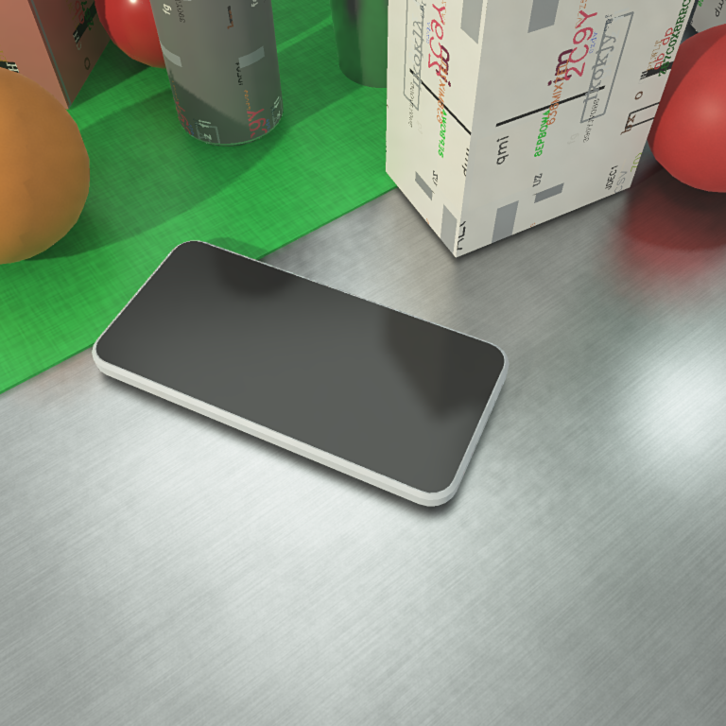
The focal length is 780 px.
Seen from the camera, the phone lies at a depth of 30 centimetres.
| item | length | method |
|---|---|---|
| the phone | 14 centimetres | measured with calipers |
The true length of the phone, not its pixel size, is 14 centimetres.
